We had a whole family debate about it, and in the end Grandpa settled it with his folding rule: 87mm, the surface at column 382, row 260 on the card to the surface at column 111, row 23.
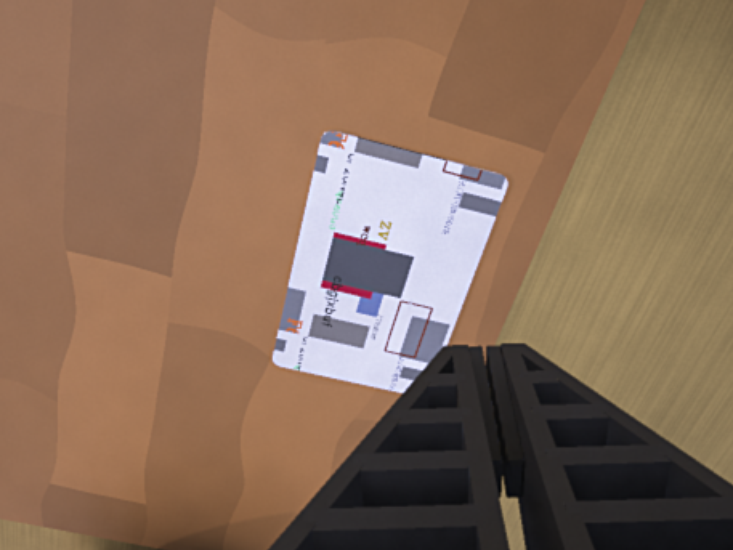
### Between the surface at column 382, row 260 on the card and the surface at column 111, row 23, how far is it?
87mm.

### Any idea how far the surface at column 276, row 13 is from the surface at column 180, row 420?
Roughly 133mm.

